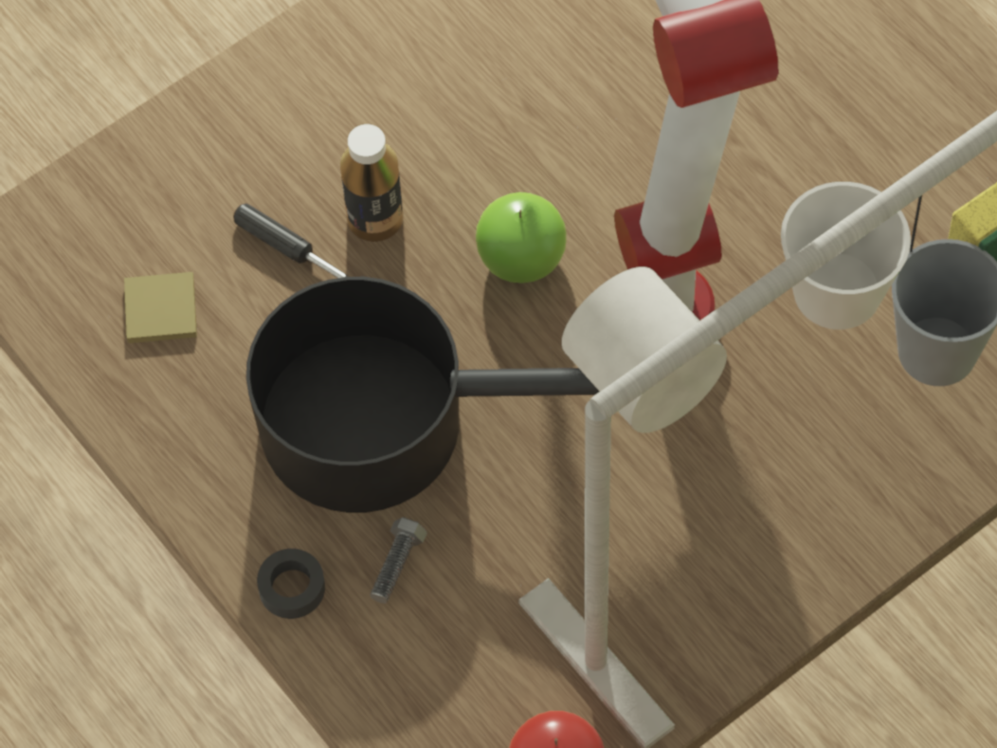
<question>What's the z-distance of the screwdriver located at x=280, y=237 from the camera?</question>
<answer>about 9 ft</answer>
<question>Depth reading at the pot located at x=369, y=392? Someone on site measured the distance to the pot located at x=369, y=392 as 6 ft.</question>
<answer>6 ft</answer>
